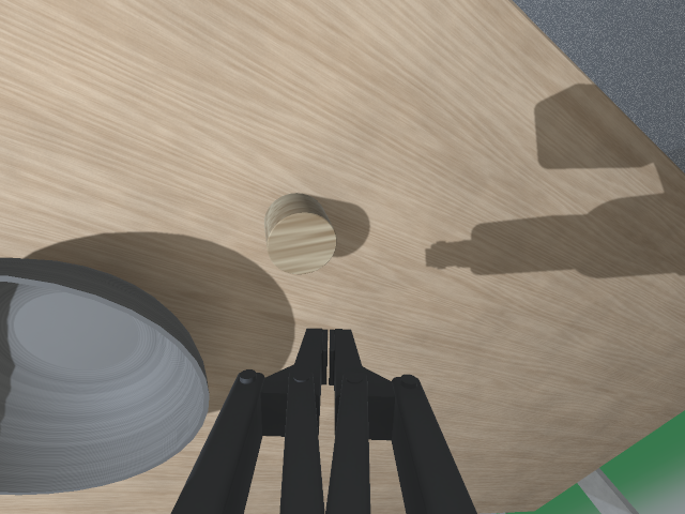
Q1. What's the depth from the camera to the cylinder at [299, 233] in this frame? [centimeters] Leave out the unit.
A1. 17.3

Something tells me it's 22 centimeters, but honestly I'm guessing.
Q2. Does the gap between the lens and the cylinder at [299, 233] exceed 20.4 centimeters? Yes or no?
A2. No

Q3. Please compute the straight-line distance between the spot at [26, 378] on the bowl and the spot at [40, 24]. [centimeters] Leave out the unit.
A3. 21.7

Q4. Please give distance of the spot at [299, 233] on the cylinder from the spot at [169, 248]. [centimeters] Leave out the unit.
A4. 8.6

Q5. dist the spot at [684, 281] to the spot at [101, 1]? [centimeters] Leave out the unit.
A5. 53.9

